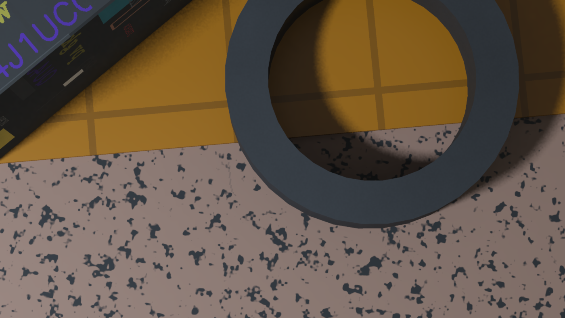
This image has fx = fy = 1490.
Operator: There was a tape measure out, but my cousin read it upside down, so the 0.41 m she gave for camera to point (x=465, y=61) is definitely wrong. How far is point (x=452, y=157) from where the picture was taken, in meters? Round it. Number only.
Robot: 0.54
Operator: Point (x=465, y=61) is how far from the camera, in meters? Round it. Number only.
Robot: 0.56
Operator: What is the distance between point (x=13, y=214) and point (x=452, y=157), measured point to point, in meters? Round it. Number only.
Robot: 0.17
